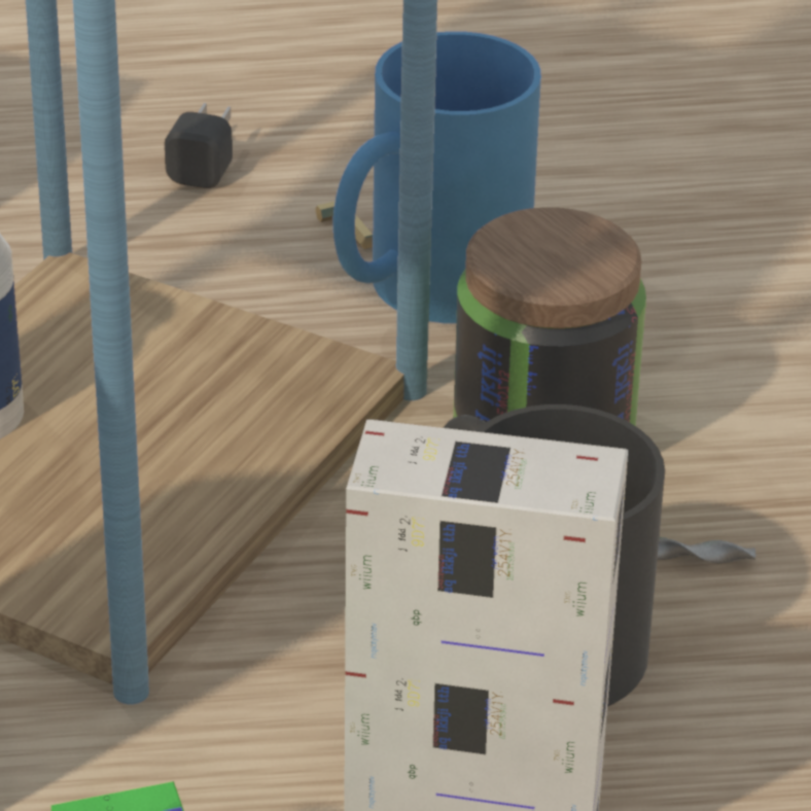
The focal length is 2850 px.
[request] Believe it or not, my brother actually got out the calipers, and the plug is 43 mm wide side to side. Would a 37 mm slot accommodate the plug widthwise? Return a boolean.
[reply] False
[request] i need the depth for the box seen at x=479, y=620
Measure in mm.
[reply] 1271 mm.
